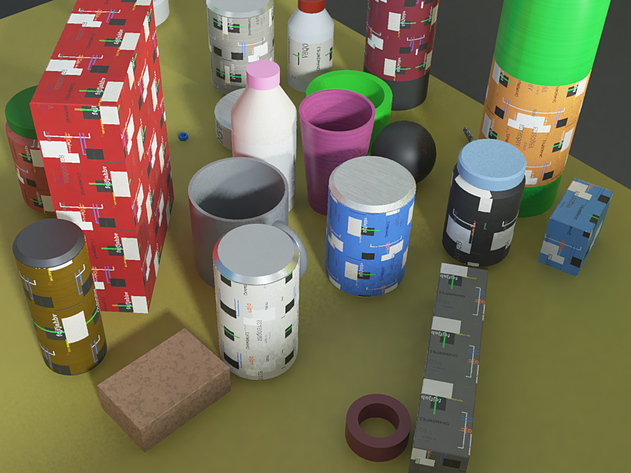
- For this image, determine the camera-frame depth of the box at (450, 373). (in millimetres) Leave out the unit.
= 697
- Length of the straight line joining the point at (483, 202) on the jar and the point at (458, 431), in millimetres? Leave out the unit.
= 219
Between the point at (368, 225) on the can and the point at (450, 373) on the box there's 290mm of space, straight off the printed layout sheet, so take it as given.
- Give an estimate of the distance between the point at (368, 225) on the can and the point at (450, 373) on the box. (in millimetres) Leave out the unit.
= 290
